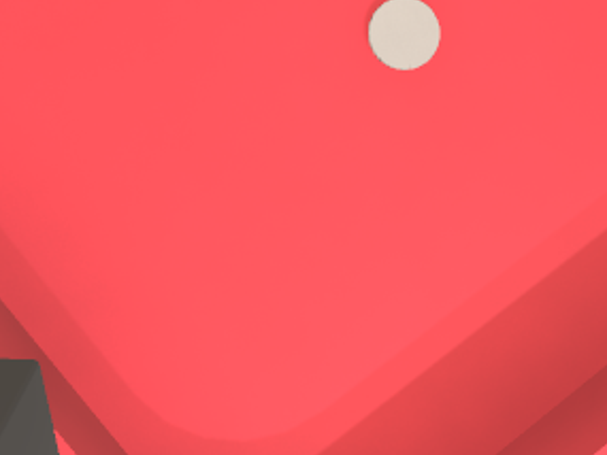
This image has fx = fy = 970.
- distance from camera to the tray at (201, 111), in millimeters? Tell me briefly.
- Looks like 275 millimetres.
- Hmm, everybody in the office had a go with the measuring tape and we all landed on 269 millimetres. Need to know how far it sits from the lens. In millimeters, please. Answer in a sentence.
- You said it's 269 millimetres.
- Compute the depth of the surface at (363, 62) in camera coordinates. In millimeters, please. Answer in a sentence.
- That's 272 millimetres.
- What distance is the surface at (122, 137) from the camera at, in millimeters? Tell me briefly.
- 268 millimetres from the camera.
